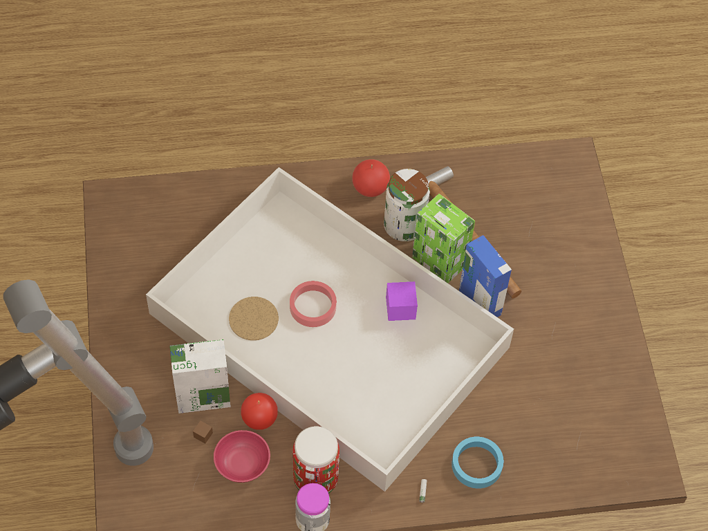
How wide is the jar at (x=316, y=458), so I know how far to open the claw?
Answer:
roughly 0.08 m
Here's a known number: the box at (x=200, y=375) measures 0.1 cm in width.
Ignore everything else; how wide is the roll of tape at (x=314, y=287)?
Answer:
roughly 0.09 m
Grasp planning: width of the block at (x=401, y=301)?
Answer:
roughly 0.06 m
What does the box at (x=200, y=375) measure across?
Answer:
I think there's been a mix-up: it looks like 0.1 m, not 0.1 cm.
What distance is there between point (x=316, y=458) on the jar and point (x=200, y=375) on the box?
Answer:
roughly 0.27 m
